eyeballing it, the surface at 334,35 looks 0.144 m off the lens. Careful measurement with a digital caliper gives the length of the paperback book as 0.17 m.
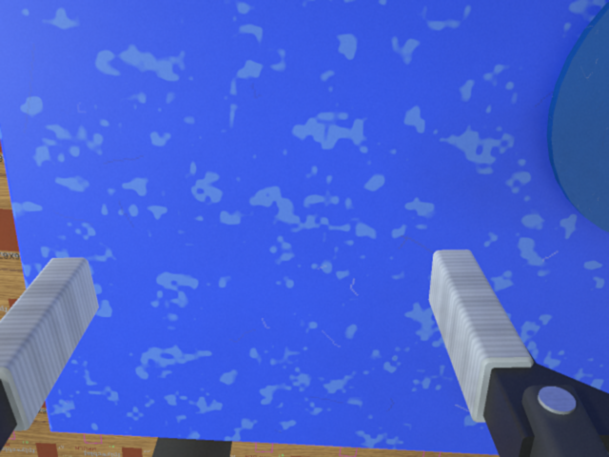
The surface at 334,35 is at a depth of 0.169 m.
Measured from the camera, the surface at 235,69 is 0.173 m away.
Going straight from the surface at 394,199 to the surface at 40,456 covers 1.358 m.
